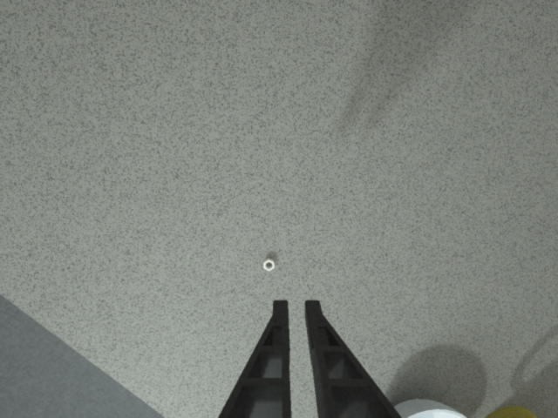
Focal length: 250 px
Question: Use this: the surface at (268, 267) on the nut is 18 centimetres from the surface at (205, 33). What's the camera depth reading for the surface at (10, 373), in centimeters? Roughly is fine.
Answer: The depth is 81 centimetres.

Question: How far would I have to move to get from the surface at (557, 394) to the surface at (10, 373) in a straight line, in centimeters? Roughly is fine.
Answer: It comes to 131 centimetres.

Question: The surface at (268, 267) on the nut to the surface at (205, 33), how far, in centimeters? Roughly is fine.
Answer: I get 18 centimetres.

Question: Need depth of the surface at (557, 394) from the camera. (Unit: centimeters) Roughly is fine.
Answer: It's 26 centimetres away.

